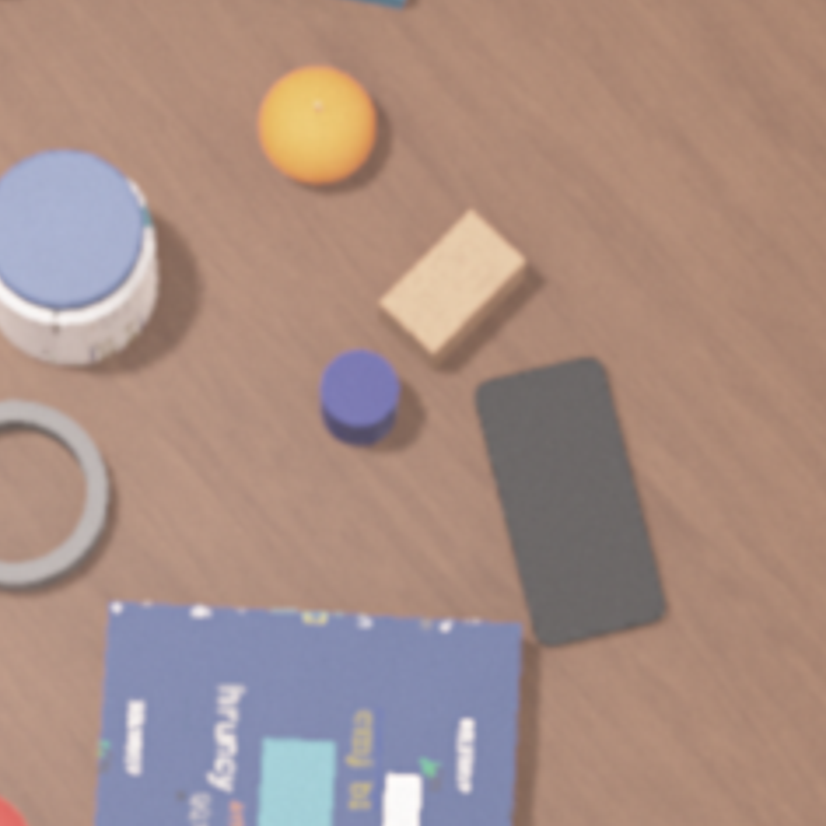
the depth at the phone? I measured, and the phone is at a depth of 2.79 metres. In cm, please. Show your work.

Distance = 279.0 cm, as given
So the depth is 279.0 cm.
